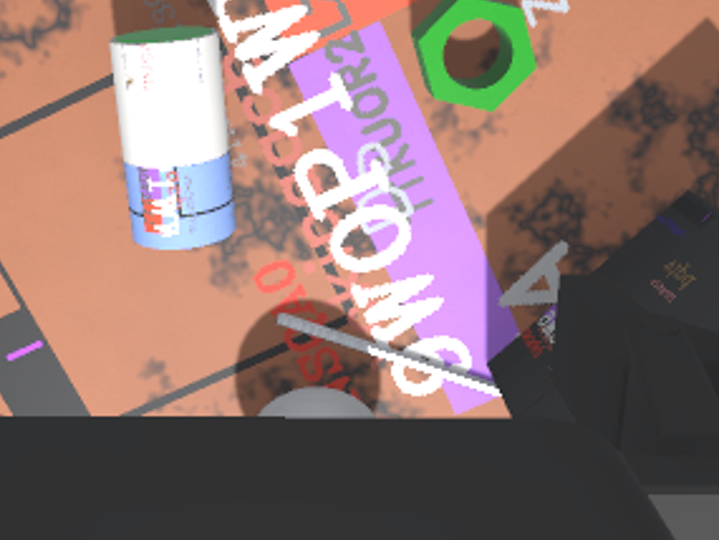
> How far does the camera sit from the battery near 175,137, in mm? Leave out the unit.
223
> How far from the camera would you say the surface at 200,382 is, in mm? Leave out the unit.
275
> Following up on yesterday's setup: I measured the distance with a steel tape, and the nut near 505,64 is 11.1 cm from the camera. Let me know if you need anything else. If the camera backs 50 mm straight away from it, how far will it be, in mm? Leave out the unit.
161
